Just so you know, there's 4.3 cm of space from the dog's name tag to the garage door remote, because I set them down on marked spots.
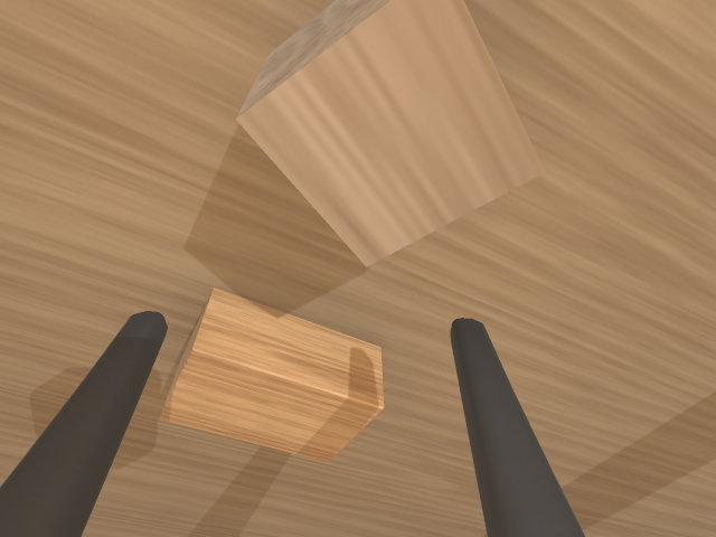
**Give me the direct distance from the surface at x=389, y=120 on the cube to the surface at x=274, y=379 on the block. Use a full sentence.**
The surface at x=389, y=120 on the cube and the surface at x=274, y=379 on the block are 8.8 cm apart.

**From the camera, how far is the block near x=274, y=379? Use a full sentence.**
The distance from the camera to the block near x=274, y=379 is 13.3 cm.

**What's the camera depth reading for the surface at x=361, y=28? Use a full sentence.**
Seen from the camera, the surface at x=361, y=28 lies at a depth of 6.3 cm.

